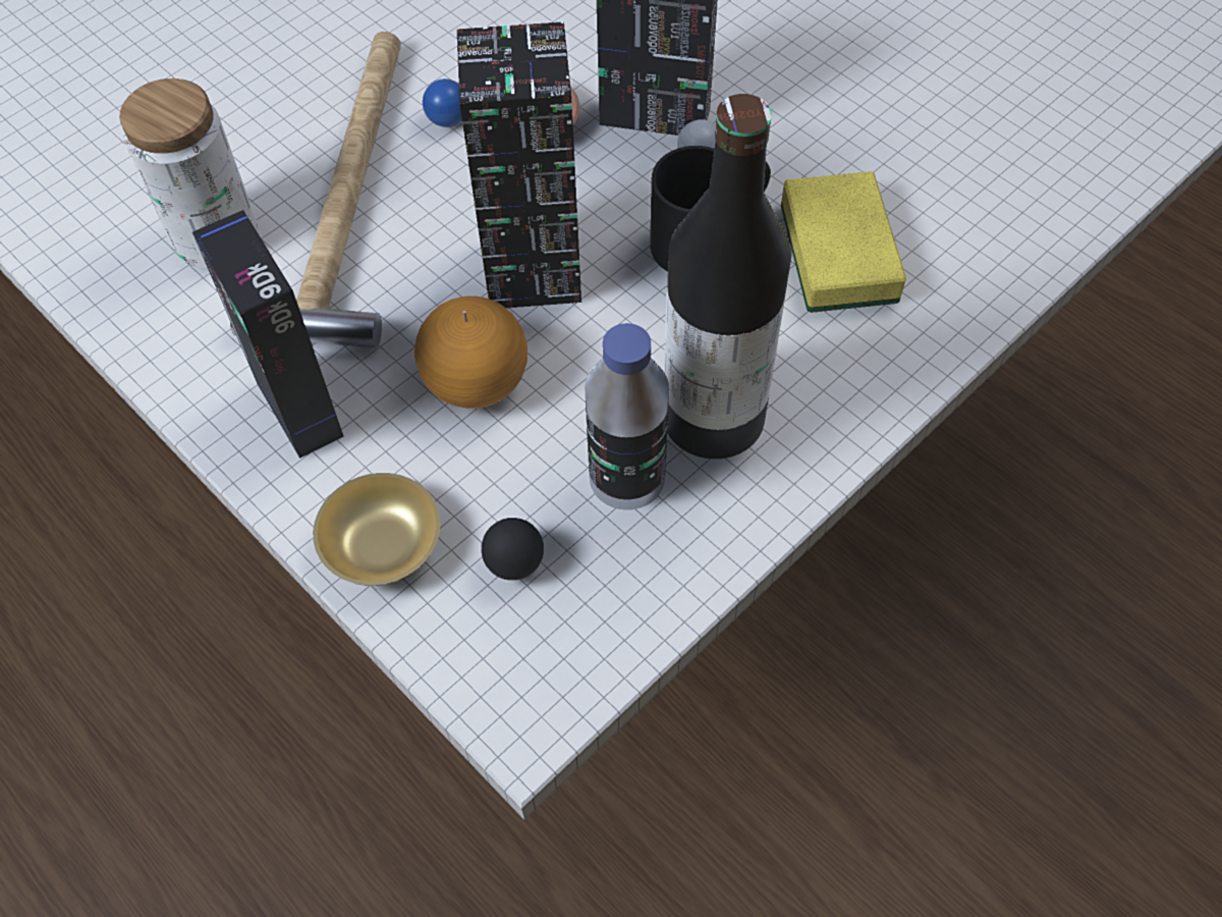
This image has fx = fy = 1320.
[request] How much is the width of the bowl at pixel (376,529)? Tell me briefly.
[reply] 8.6 cm or so.
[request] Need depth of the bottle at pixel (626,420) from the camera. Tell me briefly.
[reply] It's 83.4 cm away.
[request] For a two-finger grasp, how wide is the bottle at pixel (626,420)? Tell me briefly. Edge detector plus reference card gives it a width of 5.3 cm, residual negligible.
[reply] 5.3 cm wide.
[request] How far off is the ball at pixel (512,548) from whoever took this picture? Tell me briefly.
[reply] The depth is 88 cm.
